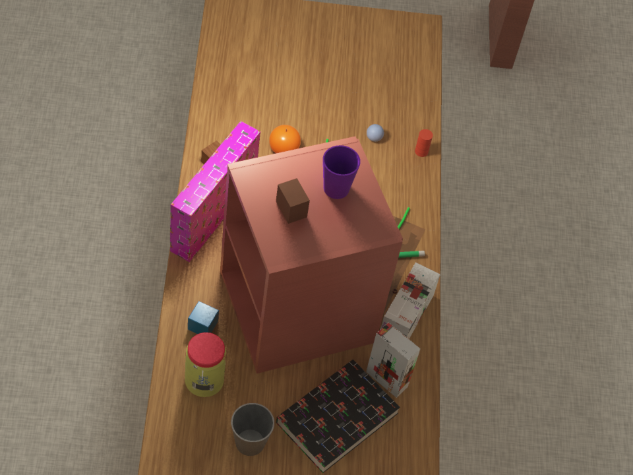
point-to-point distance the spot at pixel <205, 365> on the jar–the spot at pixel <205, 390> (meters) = 0.1
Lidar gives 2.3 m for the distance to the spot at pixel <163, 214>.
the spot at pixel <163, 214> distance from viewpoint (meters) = 2.3
